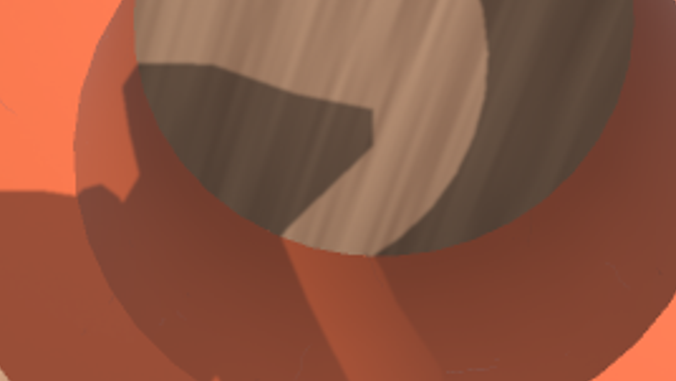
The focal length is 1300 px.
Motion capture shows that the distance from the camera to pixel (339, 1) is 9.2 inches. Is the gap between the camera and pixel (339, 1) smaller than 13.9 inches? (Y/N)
Y
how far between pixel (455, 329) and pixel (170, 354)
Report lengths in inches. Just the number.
2.2
